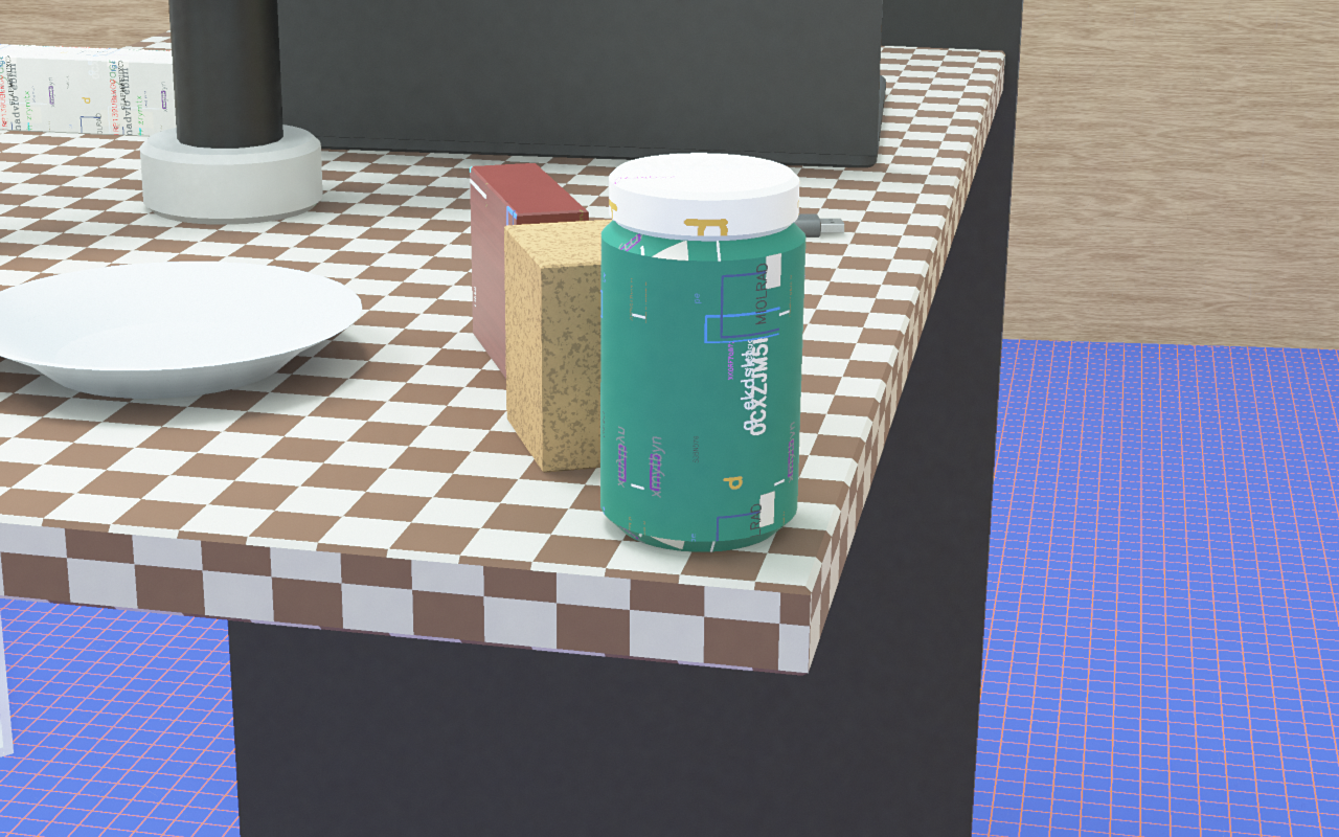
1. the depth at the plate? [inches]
Close to 36.2 inches.
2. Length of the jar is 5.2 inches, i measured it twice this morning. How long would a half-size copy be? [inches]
It works out to 2.6 inches.
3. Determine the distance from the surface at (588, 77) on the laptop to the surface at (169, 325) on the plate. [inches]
I get 15.7 inches.
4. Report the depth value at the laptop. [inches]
50.9 inches from the camera.
